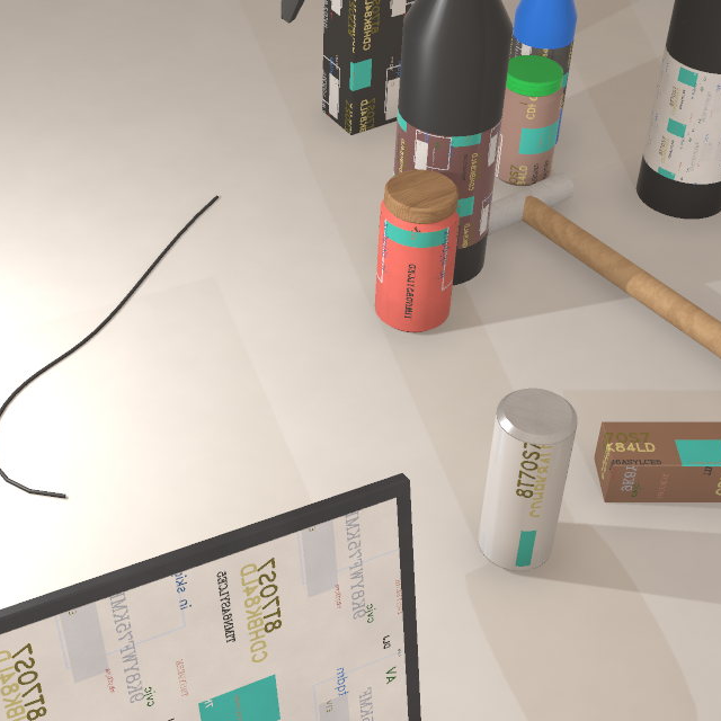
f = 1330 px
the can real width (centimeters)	5.1
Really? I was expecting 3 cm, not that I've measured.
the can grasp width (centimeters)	5.1
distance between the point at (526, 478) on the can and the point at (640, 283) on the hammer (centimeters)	34.9
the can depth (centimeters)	87.7
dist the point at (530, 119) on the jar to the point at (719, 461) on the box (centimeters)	42.4
